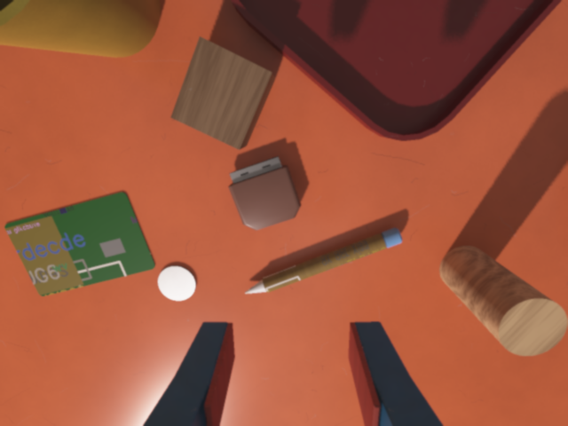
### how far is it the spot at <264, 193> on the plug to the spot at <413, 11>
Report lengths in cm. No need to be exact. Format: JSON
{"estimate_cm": 12}

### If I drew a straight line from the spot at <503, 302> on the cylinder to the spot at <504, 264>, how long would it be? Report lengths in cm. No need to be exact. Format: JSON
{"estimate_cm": 7}

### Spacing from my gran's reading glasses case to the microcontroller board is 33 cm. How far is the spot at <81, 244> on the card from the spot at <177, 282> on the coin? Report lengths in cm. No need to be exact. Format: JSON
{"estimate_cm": 7}

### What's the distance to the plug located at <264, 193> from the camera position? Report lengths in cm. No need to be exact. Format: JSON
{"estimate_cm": 19}

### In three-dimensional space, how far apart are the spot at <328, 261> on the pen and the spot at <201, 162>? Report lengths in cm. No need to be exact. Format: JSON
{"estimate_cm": 10}

